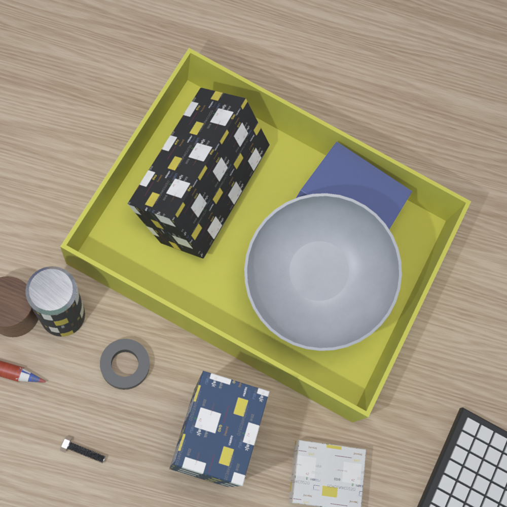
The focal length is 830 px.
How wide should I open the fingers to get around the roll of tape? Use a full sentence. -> In reality, the roll of tape is 57 millimetres wide.
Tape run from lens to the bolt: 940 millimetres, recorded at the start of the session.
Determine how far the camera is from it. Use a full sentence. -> The camera sees the bolt at a depth of 940 millimetres.
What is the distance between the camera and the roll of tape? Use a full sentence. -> The range from the camera to the roll of tape is 969 millimetres.
